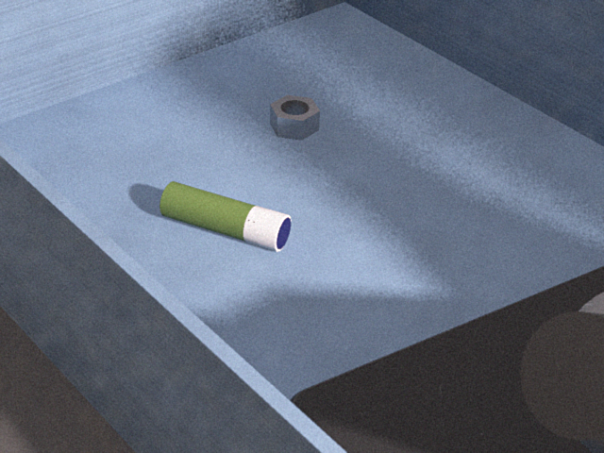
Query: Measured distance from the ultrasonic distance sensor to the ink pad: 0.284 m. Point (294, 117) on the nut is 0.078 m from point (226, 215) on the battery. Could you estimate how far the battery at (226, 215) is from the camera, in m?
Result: 0.446 m
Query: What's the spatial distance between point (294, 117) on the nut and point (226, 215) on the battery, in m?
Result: 0.078 m
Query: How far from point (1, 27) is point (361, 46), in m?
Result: 0.178 m
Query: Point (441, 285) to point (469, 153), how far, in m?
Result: 0.091 m
